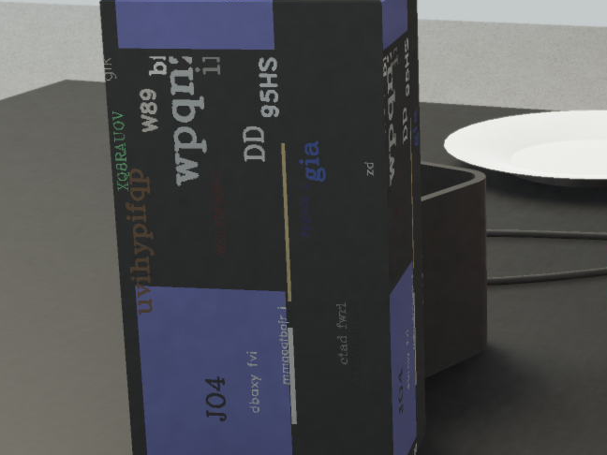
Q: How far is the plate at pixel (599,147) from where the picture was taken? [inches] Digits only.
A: 41.2
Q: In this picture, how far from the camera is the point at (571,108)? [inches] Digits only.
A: 170.5
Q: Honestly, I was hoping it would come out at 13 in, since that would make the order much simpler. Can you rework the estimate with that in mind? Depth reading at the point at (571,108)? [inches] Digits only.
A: 170.5
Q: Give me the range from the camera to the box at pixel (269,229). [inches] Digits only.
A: 21.9
